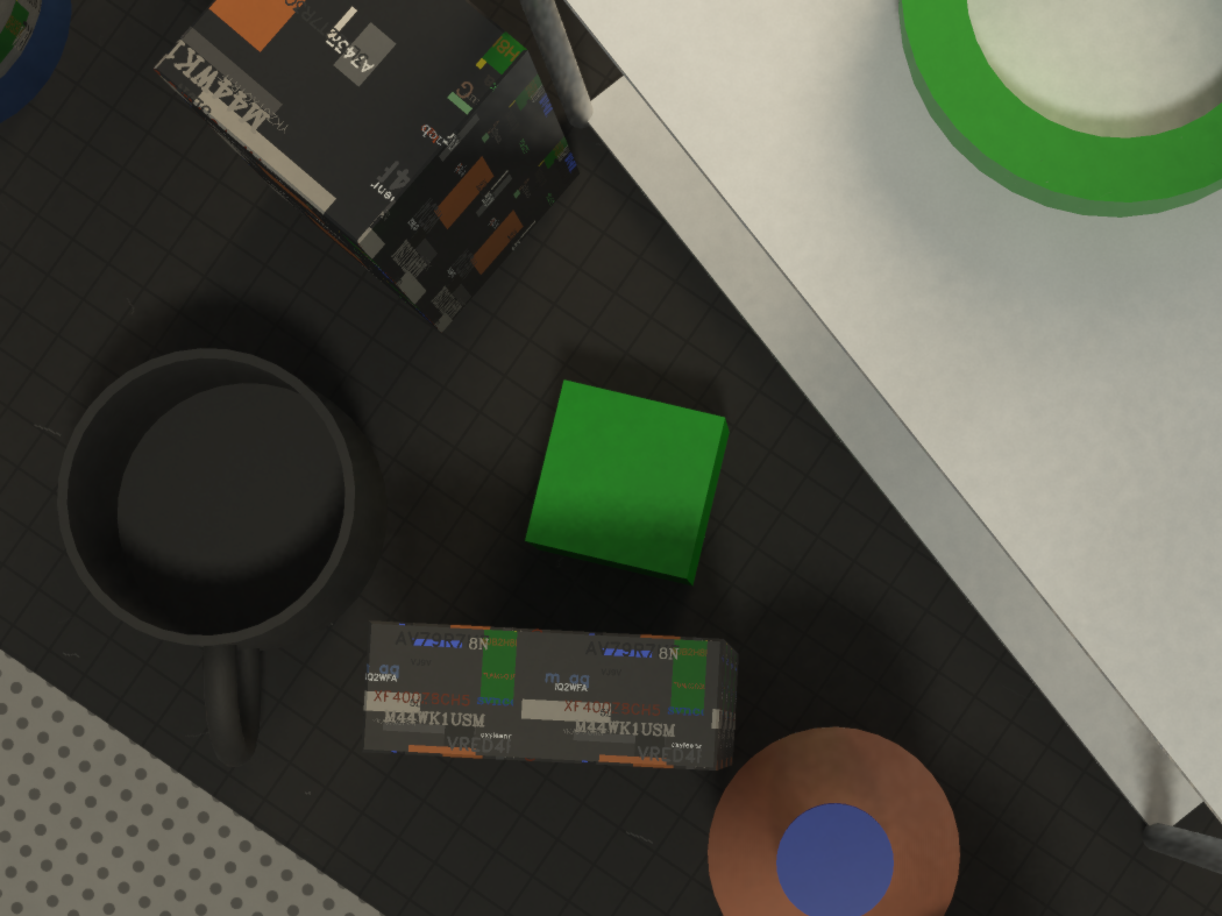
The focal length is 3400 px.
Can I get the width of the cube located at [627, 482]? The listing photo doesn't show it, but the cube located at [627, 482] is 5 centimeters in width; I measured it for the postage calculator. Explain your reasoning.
True size = 5.0 cm (given)
No estimate is needed, so the answer is 5.0 cm.
